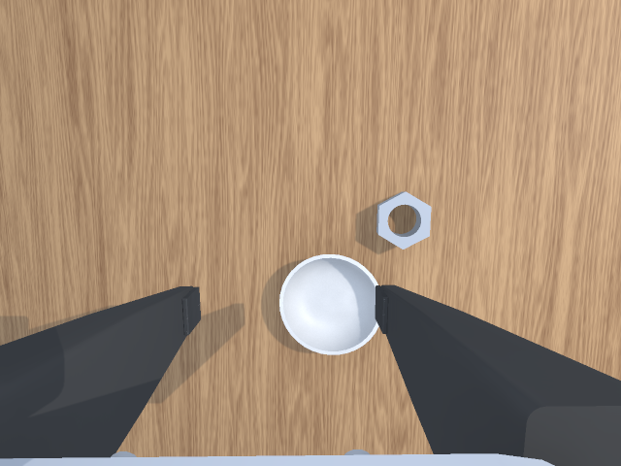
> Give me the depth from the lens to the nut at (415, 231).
Roughly 26.5cm.
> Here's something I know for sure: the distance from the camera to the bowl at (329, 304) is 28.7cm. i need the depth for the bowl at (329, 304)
28.7cm.
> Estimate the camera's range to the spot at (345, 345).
Roughly 27.5cm.
